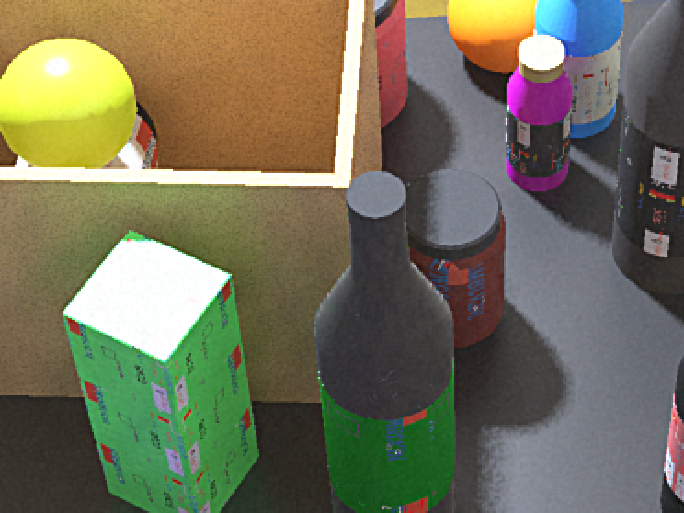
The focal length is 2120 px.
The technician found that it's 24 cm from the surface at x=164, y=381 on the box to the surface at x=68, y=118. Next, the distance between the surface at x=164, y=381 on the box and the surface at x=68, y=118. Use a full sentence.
From the surface at x=164, y=381 on the box to the surface at x=68, y=118 it is 24 cm.
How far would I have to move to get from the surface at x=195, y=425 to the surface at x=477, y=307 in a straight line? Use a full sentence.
Going straight from the surface at x=195, y=425 to the surface at x=477, y=307 covers 27.4 cm.
